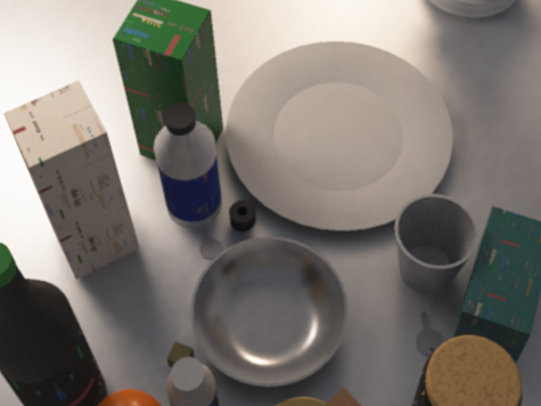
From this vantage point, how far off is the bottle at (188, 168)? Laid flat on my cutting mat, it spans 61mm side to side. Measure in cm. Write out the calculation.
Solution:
Actual size ≈ 6.1 cm (from the question)
Edges: (158, 171), (216, 159)
Apparent size = √((216 − 158)² + (171 − 159)²) = 59 px
Focal length ≈ 960 px
Depth = focal length × actual size / apparent size = 960 × 6.1 / 59 = 99.3 cm
